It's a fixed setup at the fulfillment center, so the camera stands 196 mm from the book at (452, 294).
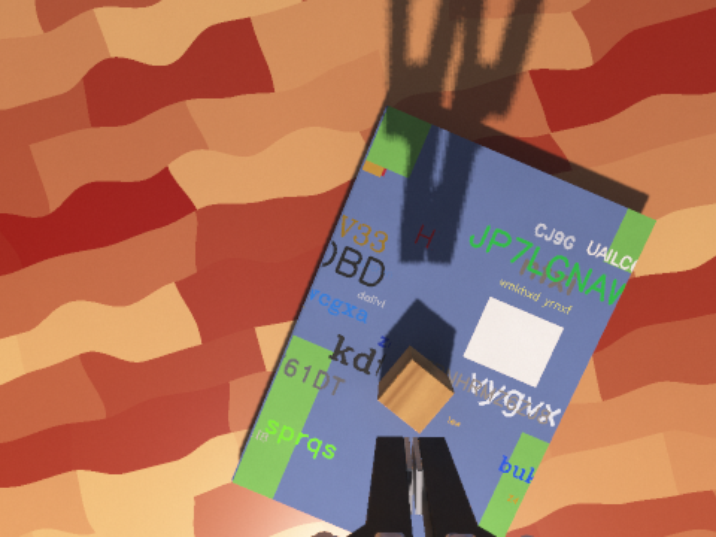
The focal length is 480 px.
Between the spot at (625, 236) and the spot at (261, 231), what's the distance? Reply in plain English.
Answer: It comes to 151 mm.
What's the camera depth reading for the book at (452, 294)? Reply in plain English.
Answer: From what you told me, 196 mm.
